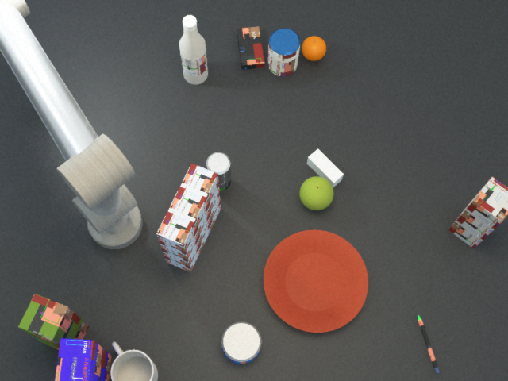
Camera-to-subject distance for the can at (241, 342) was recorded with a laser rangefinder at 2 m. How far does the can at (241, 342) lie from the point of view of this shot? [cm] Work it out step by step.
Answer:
Depth ≈ 200.0 cm (given)
So the depth is 200.0 cm.
